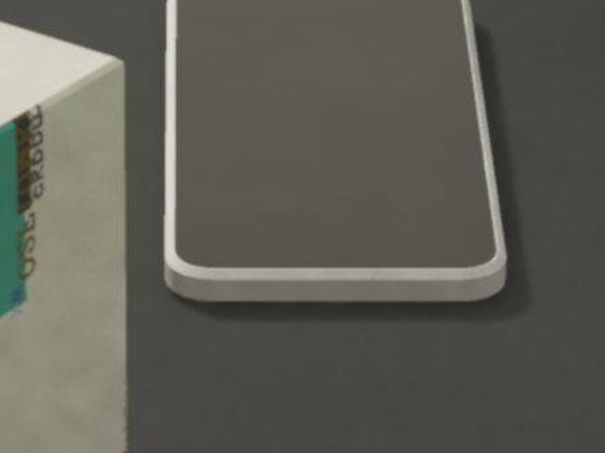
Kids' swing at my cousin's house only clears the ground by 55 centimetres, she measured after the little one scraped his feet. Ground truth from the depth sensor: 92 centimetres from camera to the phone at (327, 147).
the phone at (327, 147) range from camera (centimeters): 92
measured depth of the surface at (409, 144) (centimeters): 92.2
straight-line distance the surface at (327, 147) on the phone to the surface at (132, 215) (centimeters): 4.6
